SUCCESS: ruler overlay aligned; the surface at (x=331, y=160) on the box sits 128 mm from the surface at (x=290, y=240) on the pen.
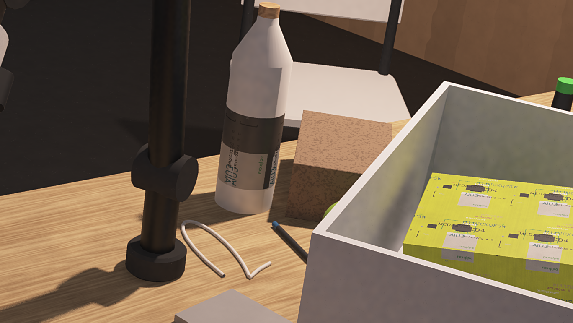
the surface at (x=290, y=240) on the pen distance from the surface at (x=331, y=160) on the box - 128 mm
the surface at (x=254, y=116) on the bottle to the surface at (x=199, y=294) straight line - 252 mm
